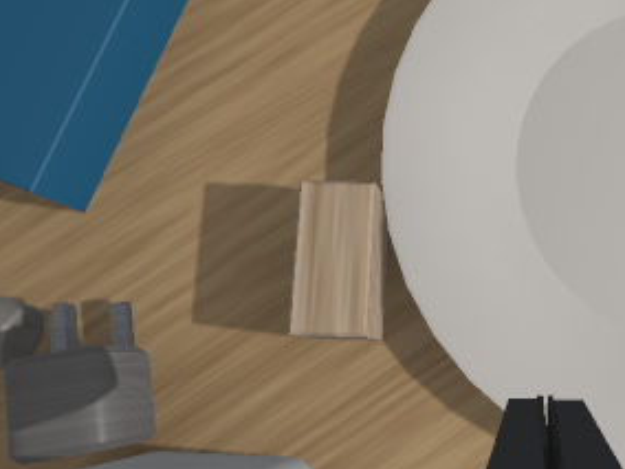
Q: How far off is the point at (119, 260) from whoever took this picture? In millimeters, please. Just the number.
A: 320
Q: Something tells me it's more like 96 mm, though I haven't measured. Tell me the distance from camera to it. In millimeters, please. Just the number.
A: 320
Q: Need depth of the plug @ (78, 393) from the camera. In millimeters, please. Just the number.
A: 269
